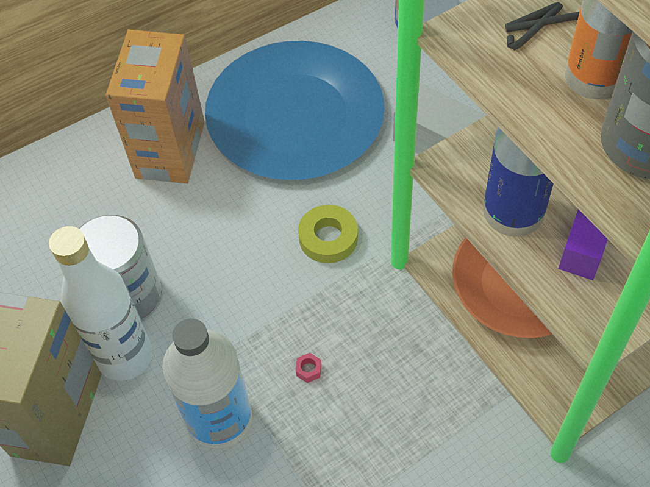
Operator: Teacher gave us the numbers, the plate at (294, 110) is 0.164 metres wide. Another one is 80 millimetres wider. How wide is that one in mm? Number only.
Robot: 244
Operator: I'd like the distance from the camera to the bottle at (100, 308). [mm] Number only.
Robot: 675
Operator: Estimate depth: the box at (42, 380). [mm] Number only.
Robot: 656
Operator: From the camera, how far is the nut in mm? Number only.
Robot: 771
